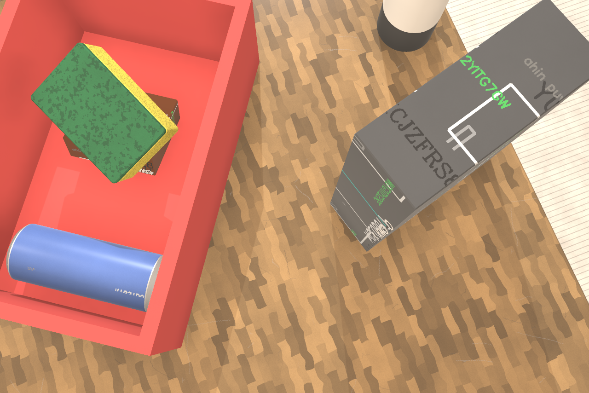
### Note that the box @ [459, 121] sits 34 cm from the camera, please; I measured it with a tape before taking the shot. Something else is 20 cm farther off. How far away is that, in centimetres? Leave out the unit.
54

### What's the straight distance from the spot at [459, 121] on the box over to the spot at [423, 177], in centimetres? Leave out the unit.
4.2

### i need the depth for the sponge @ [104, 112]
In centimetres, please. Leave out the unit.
45.8

